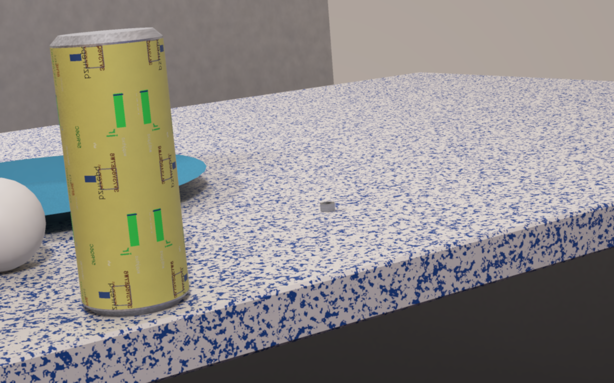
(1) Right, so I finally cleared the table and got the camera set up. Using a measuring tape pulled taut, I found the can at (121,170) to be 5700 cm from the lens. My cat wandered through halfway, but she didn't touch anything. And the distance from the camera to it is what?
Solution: It looks closer to 48.5 cm, so I'd double-check that 5700 cm.
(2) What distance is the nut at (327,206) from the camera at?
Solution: 69.1 cm
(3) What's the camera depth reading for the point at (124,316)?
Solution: 50.2 cm
